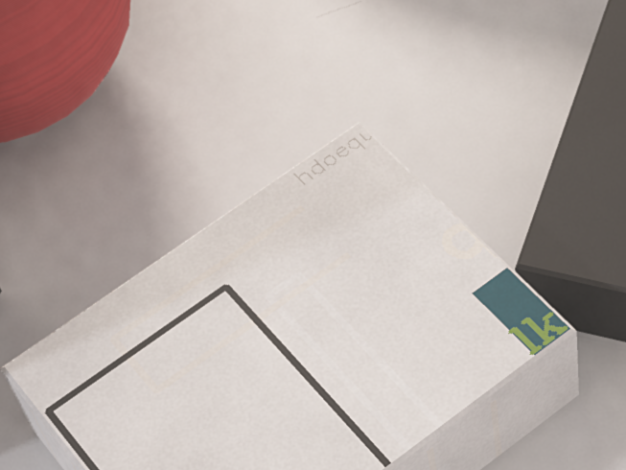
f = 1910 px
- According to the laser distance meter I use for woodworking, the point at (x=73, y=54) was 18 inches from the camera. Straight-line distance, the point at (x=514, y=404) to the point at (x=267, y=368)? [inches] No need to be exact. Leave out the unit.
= 2
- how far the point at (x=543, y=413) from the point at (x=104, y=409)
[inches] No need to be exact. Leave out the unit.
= 4
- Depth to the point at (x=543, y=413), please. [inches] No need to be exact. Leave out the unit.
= 17
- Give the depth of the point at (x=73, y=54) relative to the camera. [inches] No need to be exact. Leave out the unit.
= 18
